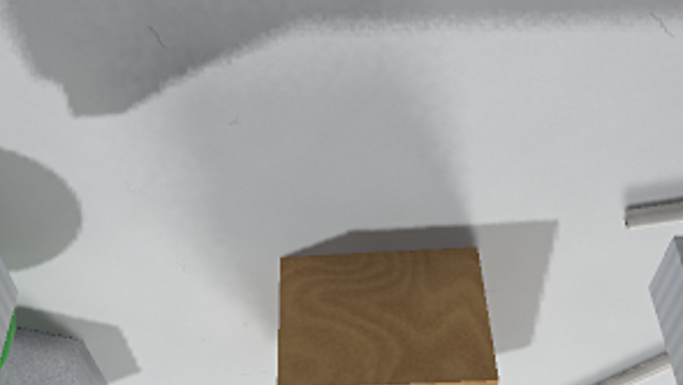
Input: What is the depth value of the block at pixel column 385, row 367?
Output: about 16.3 cm
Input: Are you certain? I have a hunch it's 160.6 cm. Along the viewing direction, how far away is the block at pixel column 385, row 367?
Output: about 16.3 cm
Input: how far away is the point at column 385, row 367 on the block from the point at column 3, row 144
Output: about 8 cm
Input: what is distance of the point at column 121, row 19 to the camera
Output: about 12.9 cm
